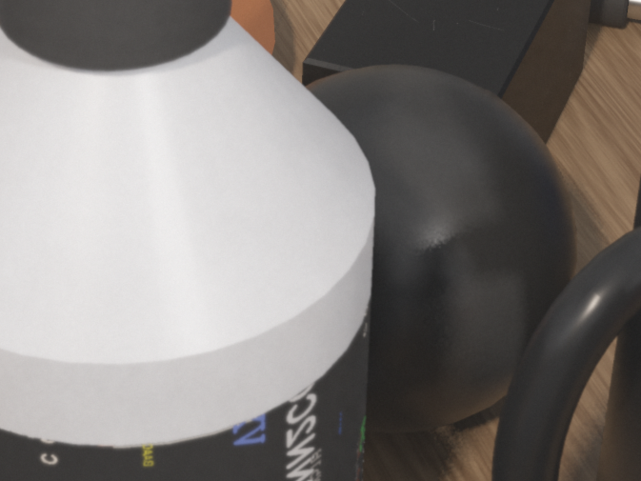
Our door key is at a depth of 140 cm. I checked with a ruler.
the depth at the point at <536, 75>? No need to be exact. 43 cm
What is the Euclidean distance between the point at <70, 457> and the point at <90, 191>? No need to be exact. 4 cm
